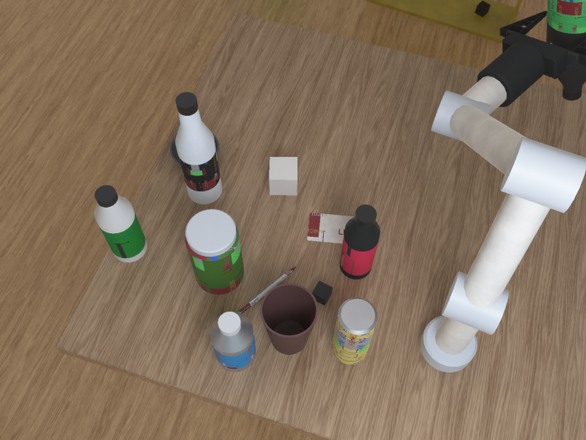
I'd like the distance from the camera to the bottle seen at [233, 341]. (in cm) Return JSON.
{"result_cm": 83.8}
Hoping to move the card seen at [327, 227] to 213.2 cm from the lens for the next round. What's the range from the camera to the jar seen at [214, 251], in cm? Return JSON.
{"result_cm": 86.2}
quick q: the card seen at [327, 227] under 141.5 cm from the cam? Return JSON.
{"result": true}
